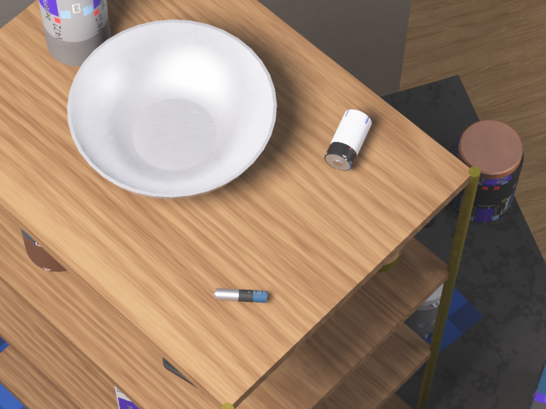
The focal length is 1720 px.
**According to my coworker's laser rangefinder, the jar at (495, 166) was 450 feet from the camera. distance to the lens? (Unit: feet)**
It looks closer to 6.8 feet, so I'd double-check that 450 feet.

